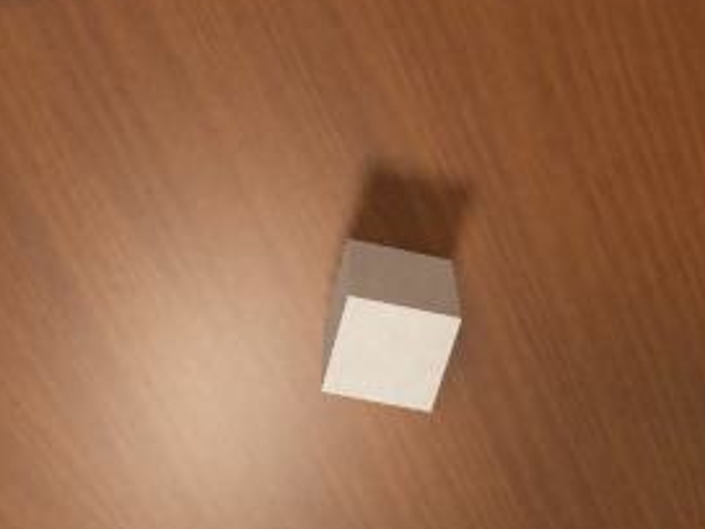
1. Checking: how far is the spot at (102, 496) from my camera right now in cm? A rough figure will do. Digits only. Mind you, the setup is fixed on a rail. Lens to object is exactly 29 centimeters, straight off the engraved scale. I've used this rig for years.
29
